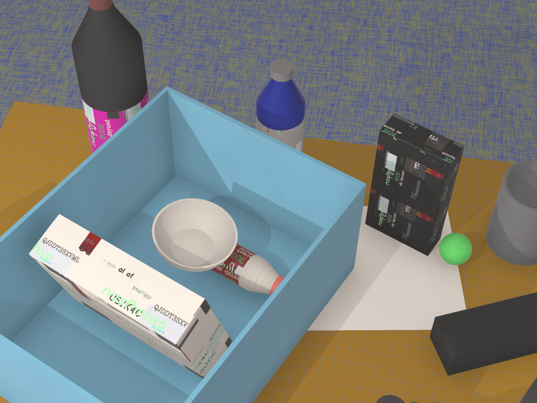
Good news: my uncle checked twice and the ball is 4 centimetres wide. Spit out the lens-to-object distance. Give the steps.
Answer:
Actual size = 4.0 cm (as stated)
Edges: (439, 248), (471, 248)
Size in pixels = 471 - 439 = 32 px
Focal length ~ 900 px
Distance = focal length * actual size / size in pixels = 900 * 4.0 / 32 = 112.5 cm
